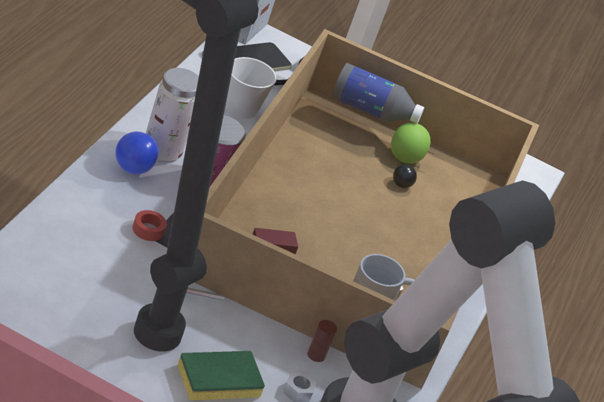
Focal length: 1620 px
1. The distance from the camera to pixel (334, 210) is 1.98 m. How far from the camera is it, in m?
Based on your figure, 1.98 m.
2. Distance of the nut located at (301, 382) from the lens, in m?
That's 1.73 m.
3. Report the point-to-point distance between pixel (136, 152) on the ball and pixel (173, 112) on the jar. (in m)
Straight line: 0.07 m.
